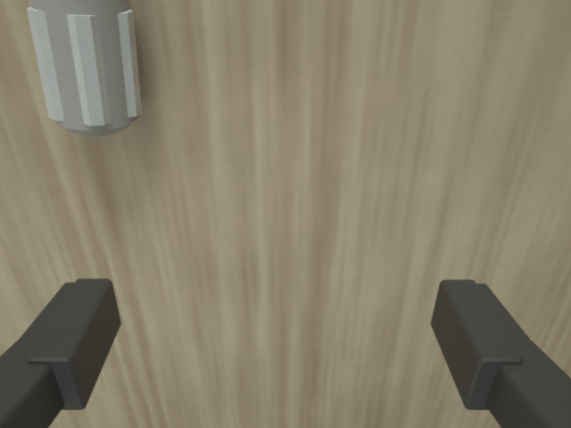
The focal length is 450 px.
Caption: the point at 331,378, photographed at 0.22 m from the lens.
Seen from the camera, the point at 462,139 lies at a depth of 0.15 m.
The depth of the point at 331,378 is 0.22 m.
